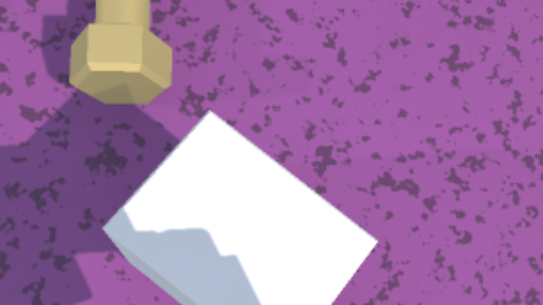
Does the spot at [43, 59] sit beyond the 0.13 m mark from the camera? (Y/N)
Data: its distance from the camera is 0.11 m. N
